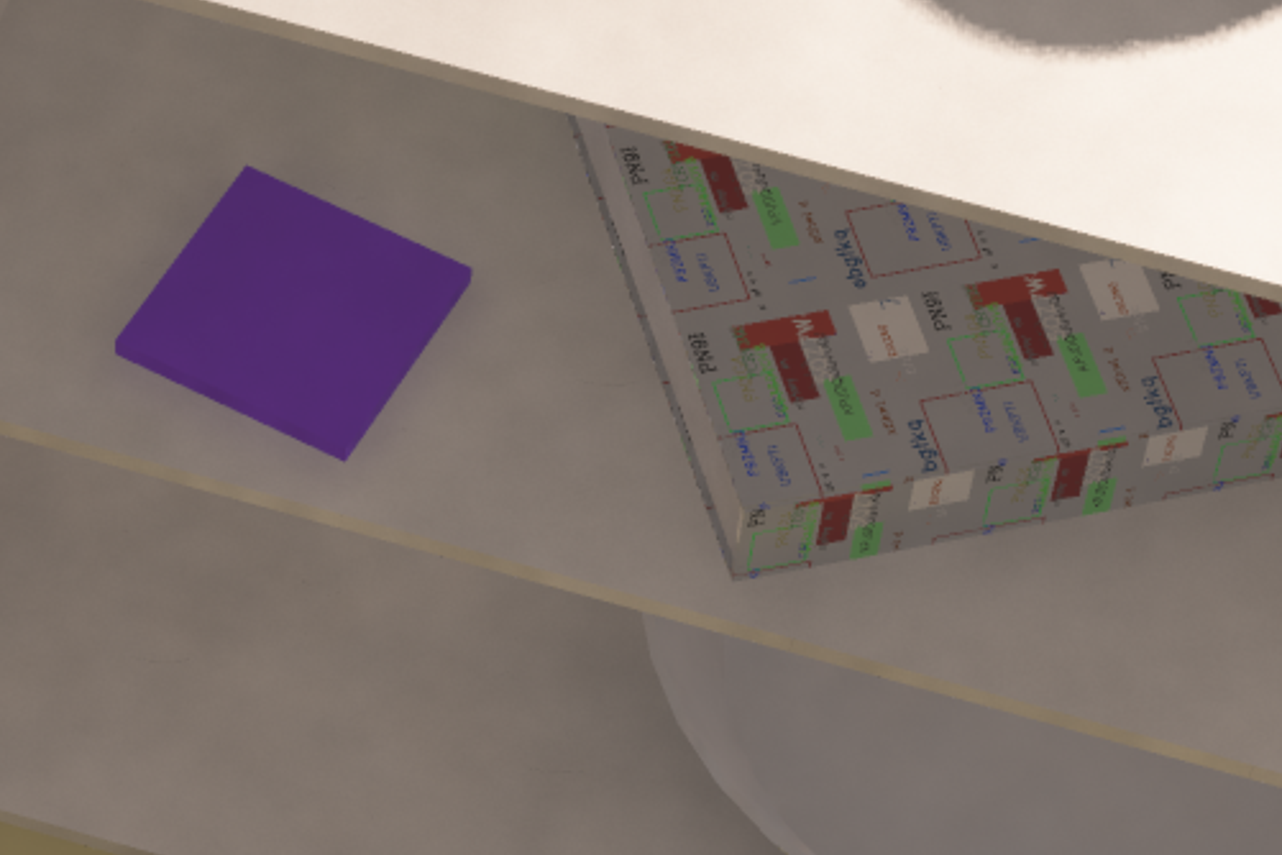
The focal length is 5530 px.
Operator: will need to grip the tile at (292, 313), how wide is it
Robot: Roughly 7 centimeters
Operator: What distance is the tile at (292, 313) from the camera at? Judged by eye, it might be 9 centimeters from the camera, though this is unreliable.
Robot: Roughly 135 centimeters
